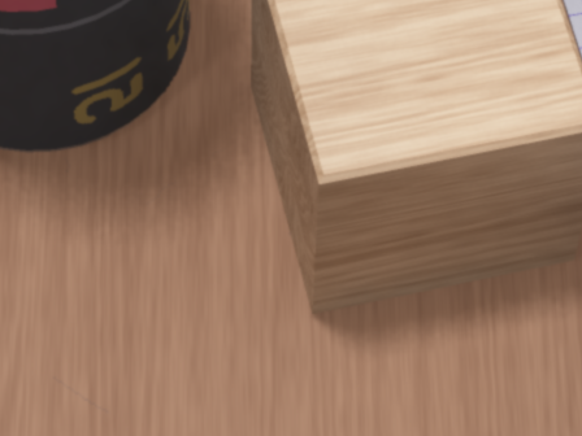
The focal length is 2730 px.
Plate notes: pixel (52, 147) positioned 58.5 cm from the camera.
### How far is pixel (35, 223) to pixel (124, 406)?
about 4.7 cm

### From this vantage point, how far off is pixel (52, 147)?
58.5 cm

